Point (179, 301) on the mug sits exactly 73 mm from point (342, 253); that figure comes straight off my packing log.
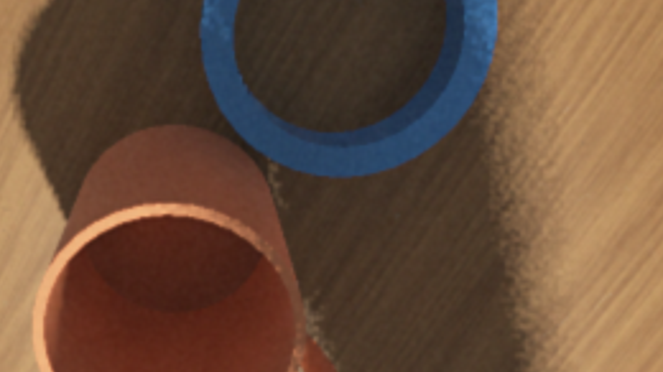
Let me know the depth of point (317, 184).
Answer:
The camera is 407 mm from point (317, 184).
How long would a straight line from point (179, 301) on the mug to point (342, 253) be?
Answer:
That's given as 73 mm.
